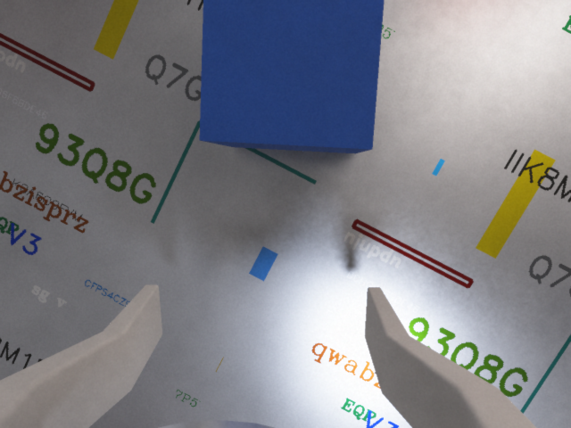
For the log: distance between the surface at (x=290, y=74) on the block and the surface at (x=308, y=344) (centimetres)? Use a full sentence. In the real scene, the surface at (x=290, y=74) on the block and the surface at (x=308, y=344) are separated by 11.8cm, point to point.
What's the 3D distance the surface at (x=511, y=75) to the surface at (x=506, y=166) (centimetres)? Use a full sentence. Measured in 3D, the distance from the surface at (x=511, y=75) to the surface at (x=506, y=166) is 3.6cm.
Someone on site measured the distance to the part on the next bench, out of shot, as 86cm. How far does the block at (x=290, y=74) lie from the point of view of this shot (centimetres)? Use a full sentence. The distance from the camera to the block at (x=290, y=74) is 12.3cm.
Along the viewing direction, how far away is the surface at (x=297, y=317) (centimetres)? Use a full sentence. Measured from the camera, the surface at (x=297, y=317) is 18.6cm away.
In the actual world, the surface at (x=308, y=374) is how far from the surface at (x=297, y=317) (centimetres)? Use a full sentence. A straight line from the surface at (x=308, y=374) to the surface at (x=297, y=317) would be 2.7cm long.
